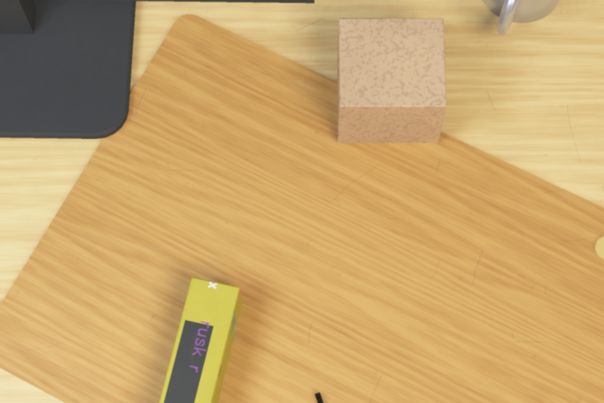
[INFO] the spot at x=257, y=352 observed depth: 100.3 centimeters
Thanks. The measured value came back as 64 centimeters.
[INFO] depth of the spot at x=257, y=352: 64 centimeters
